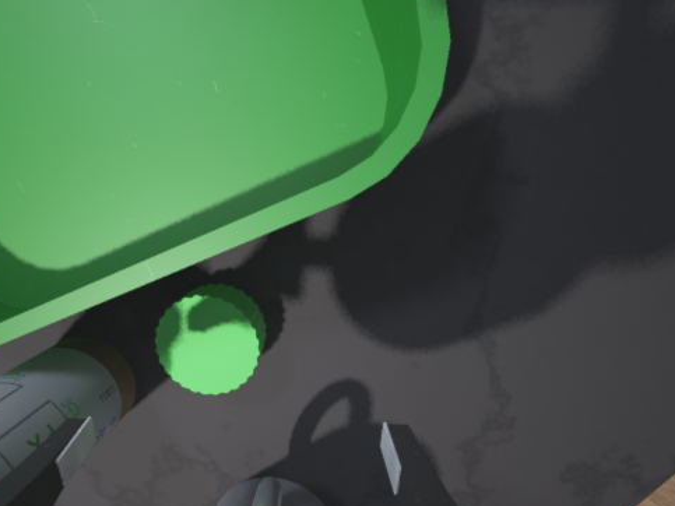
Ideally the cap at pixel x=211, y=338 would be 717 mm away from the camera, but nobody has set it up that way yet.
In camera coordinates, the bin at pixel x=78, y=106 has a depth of 155 mm.
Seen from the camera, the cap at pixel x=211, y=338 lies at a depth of 153 mm.
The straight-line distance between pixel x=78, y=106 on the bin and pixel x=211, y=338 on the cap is 113 mm.
